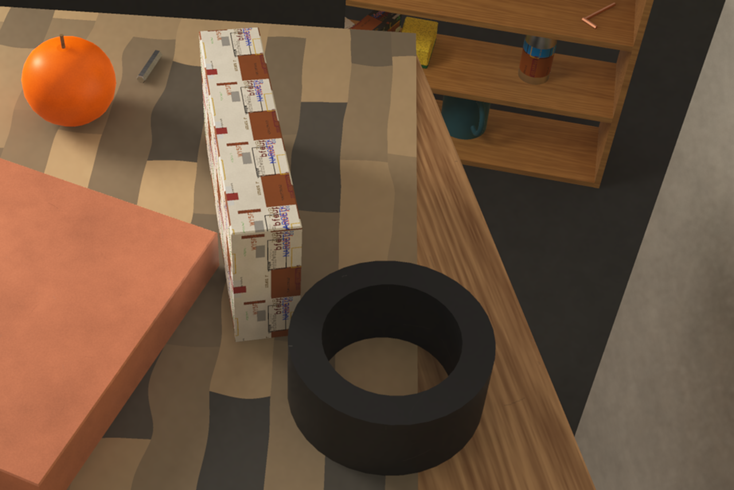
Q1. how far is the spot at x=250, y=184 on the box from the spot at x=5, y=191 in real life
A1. roughly 17.2 cm

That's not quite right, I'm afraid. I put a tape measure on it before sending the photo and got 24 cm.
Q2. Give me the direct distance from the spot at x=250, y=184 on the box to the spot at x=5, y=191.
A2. 24 cm

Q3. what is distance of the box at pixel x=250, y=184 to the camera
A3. roughly 85.4 cm

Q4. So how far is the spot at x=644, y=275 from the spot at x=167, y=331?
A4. roughly 85.7 cm

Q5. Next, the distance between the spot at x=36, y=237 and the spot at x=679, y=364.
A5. roughly 90.6 cm

